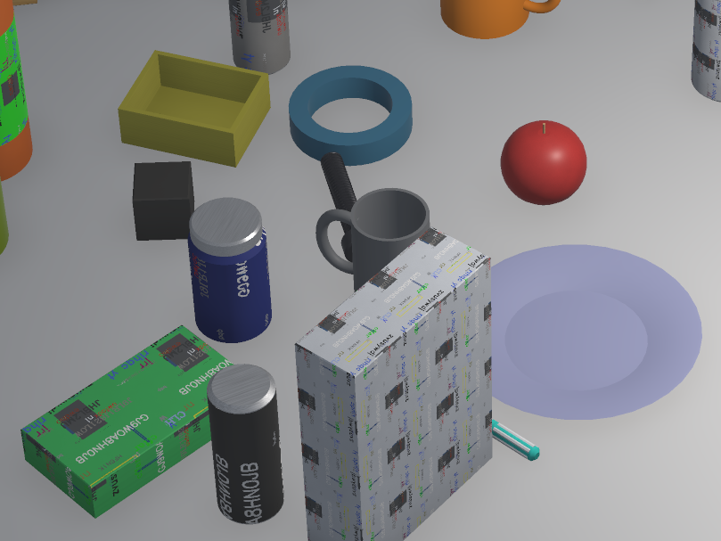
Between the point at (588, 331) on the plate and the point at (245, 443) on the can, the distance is 0.36 m.
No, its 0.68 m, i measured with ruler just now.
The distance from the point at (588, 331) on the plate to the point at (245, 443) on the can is 0.68 m.
